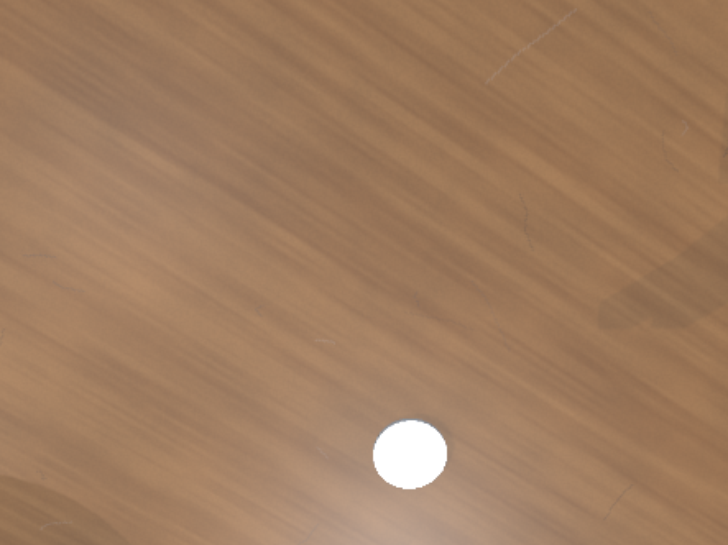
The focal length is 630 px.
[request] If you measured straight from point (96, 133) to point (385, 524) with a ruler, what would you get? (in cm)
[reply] Roughly 15.1cm.
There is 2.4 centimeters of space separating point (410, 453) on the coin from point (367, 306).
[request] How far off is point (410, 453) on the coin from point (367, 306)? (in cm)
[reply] I get 2.4cm.
